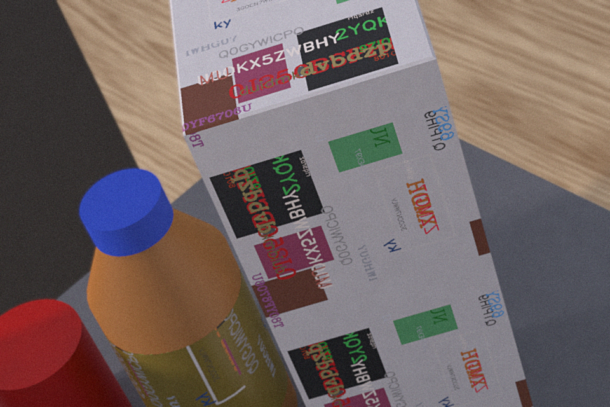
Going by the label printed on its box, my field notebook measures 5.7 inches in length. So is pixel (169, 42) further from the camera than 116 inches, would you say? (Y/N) N
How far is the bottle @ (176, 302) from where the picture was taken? roughly 20 inches
